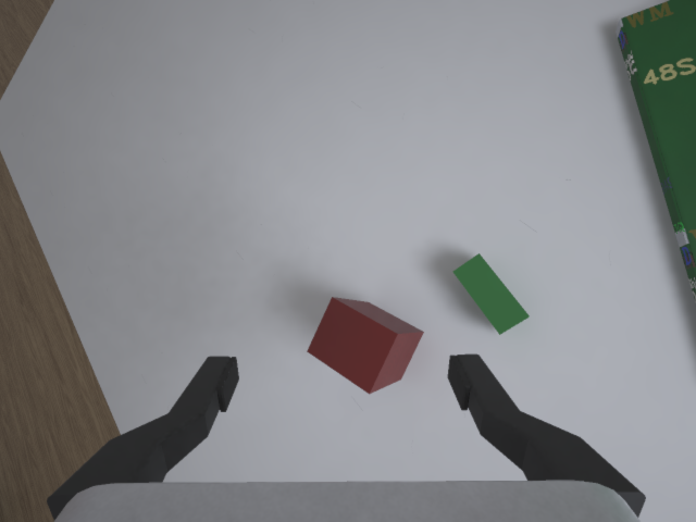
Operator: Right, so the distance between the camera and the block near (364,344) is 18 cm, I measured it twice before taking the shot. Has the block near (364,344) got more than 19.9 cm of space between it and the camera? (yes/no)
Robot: no
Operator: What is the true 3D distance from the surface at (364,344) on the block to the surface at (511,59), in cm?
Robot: Straight line: 19.4 cm.
